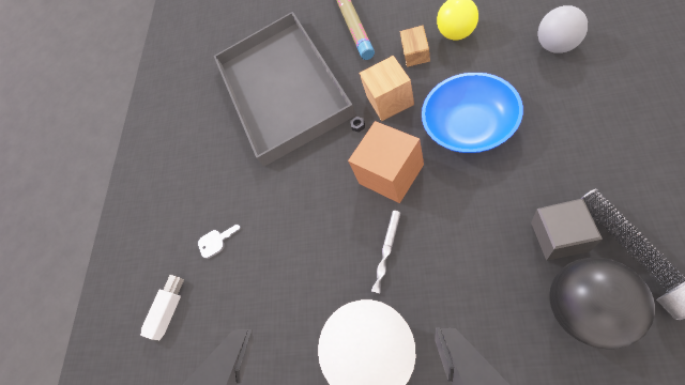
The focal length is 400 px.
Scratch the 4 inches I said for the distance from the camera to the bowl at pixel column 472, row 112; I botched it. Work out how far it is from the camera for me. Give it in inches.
15 inches
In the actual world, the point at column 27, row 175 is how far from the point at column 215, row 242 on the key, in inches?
80 inches
